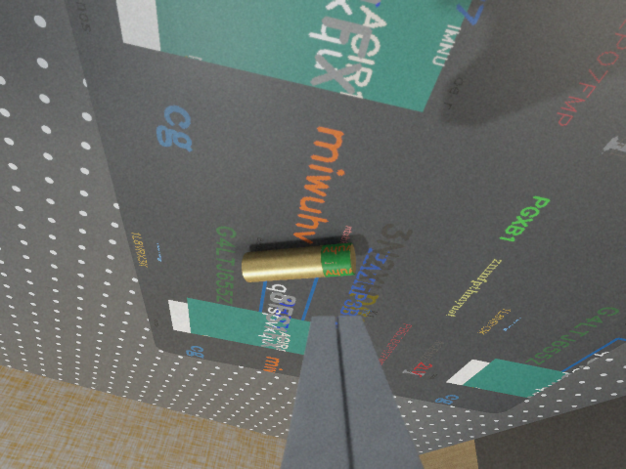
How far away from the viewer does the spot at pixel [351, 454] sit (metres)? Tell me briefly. Close to 0.09 m.
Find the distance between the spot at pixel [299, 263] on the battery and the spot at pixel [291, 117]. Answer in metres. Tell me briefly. Around 0.08 m.
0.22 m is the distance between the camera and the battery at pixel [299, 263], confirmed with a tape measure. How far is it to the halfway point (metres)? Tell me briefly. That comes to 0.11 m.
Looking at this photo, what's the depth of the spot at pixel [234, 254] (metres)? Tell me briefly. Depth: 0.25 m.
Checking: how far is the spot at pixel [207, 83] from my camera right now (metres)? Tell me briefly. It's 0.16 m away.
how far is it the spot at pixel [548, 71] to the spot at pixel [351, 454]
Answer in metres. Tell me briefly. 0.14 m
